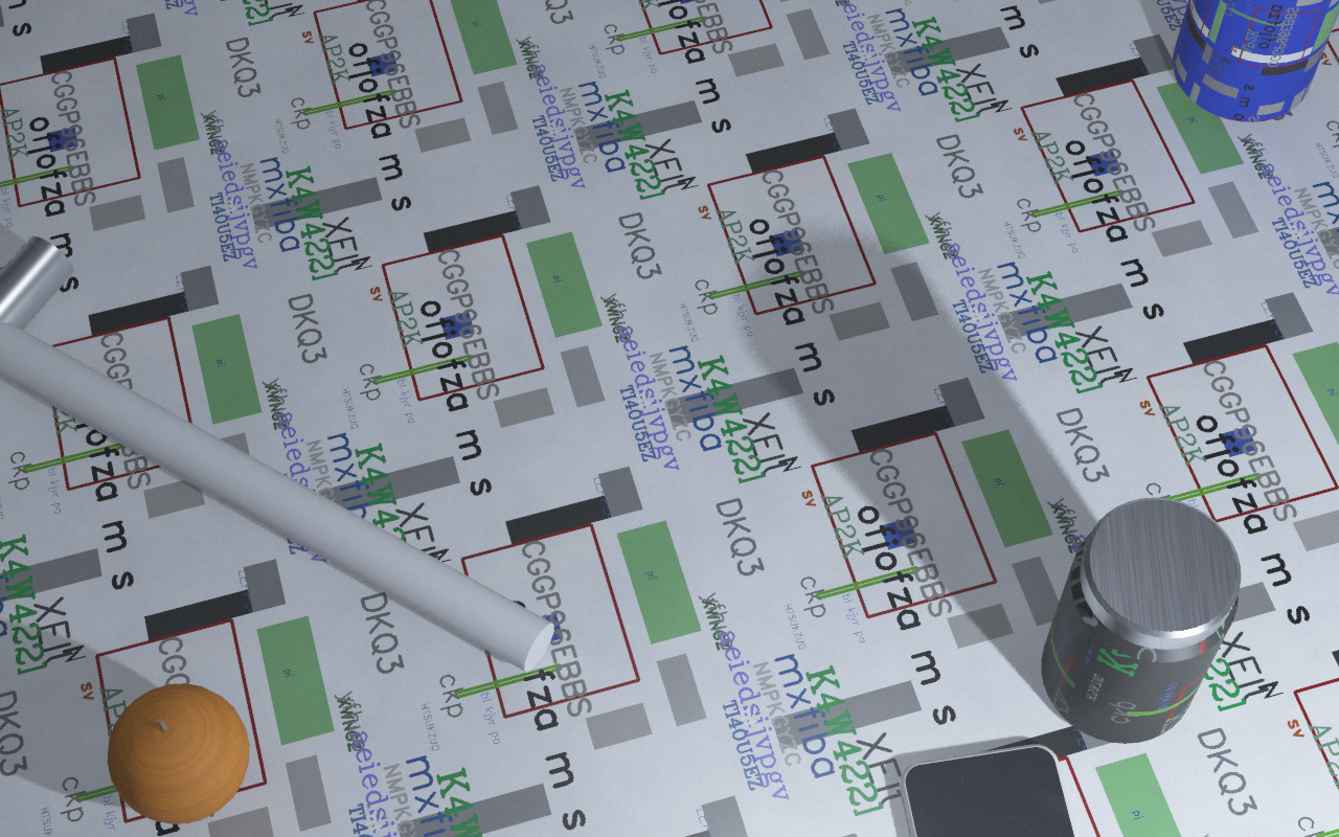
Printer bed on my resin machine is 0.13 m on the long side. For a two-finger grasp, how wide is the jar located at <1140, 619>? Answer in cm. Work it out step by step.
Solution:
Depth ~ 88.4 cm
Edges: (1066, 583), (1213, 657)
Size in the image = sqrt((1213 - 1066)**2 + (657 - 583)**2) = 165 px
Focal length ~ 2160 px
Physical size = depth * size in the image / focal length = 88.4 * 165 / 2160 = 6.8 cm
